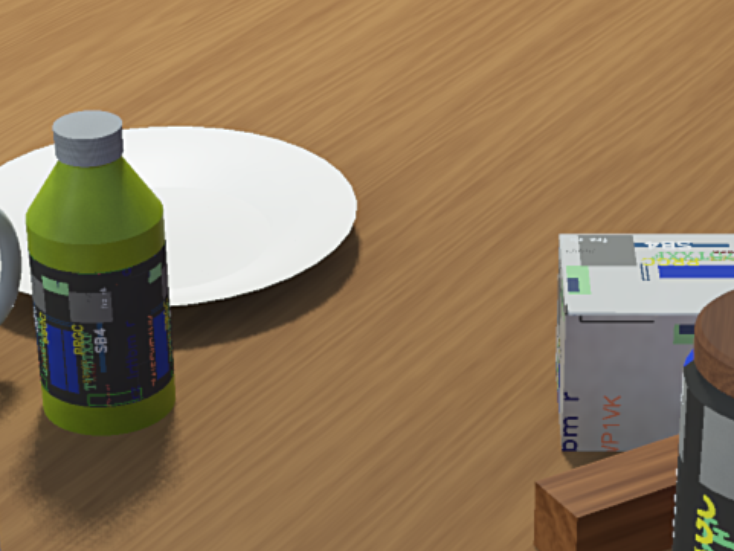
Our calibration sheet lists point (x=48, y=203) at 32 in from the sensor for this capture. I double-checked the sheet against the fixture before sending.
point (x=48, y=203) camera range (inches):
32
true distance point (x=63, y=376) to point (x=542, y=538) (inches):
7
